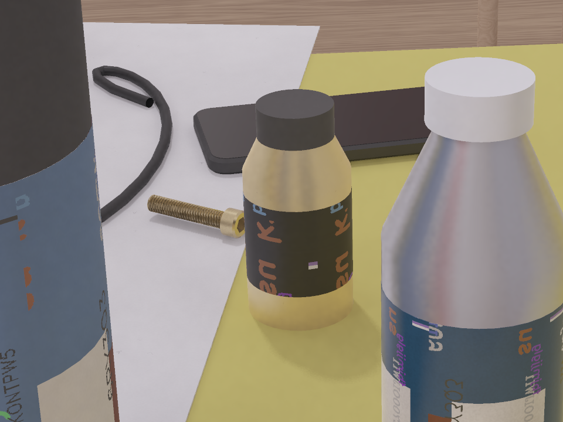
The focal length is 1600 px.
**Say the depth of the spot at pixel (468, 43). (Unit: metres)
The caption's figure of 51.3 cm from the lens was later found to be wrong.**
2.811

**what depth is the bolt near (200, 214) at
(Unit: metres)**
0.701

